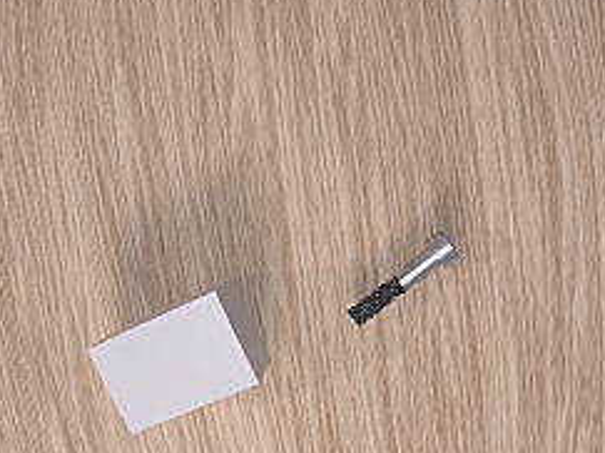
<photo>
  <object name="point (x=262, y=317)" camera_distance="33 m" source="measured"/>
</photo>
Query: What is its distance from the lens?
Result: Roughly 33.3 cm. The 33 m figure must have the wrong number or unit.
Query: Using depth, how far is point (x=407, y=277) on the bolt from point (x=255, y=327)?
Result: 8.7 cm
